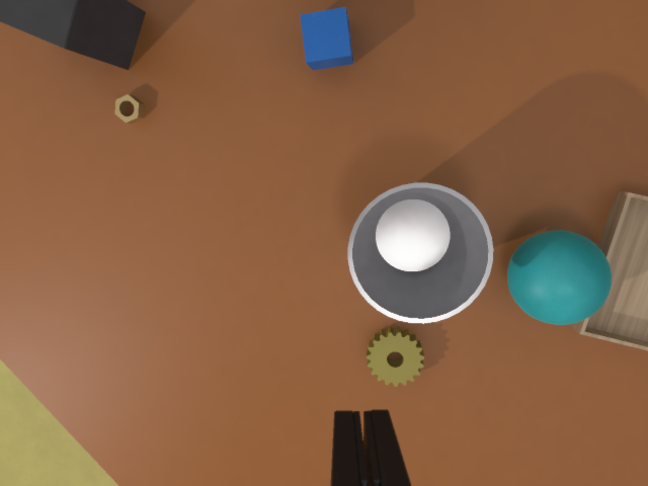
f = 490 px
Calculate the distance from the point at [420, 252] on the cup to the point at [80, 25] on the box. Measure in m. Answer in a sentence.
It comes to 0.286 m.
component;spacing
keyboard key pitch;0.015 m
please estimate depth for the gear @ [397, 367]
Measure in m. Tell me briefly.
Roughly 0.393 m from the viewpoint.
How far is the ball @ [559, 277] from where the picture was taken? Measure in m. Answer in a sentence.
It's roughly 0.316 m from the lens.
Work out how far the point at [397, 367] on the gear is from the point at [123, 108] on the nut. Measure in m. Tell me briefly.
Roughly 0.303 m.
